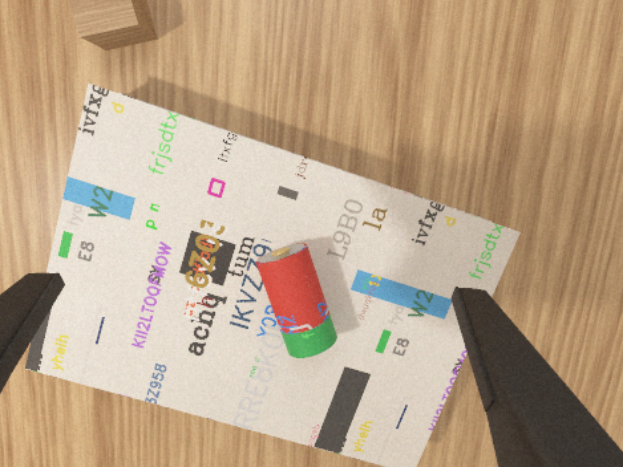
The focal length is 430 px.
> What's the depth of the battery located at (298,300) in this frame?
About 7.7 inches
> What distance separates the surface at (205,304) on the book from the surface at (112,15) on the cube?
About 5.7 inches
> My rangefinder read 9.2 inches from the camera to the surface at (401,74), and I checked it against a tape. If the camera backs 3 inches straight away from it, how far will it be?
12.2 inches
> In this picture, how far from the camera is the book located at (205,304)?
About 8.7 inches
